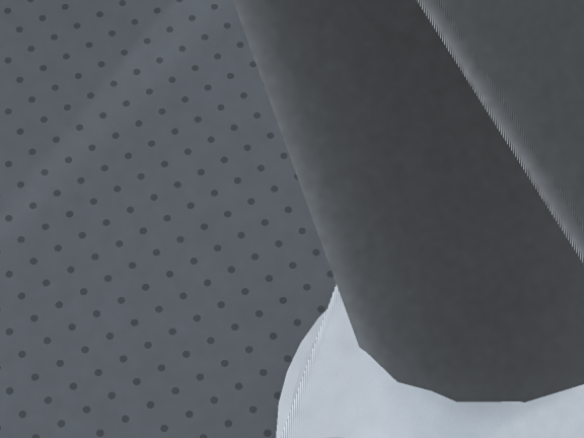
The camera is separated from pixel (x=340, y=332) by 17.6 inches.
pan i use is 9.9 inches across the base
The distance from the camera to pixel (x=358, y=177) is 13 inches.
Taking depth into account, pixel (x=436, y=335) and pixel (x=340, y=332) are 2.6 inches apart.
